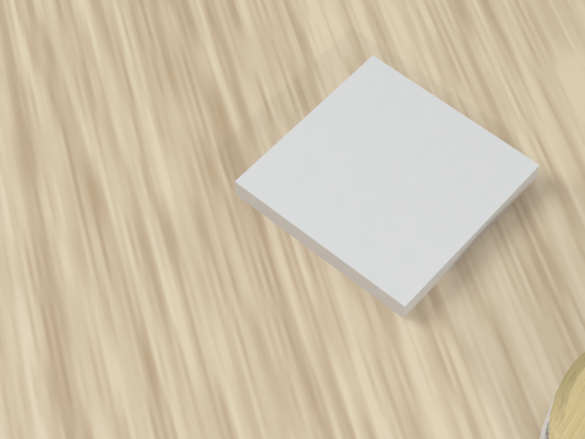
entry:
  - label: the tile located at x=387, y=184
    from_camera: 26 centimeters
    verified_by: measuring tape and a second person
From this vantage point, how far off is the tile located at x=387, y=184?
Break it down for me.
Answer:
Distance from the camera ≈ 26.0 cm, as given
So the depth is 26.0 cm.
